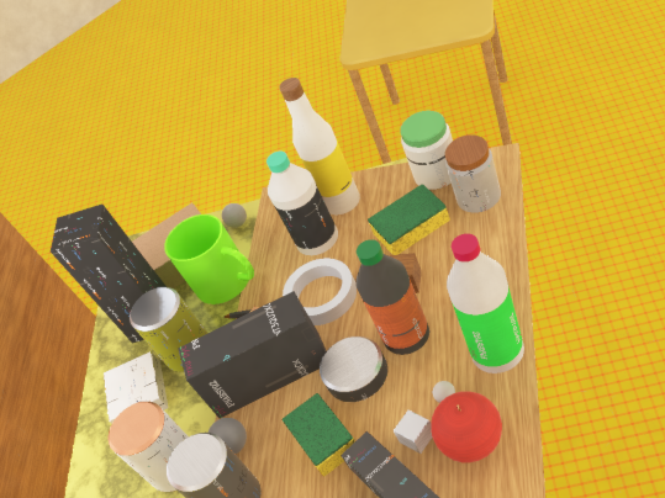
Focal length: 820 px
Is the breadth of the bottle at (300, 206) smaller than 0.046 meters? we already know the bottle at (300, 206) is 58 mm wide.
No
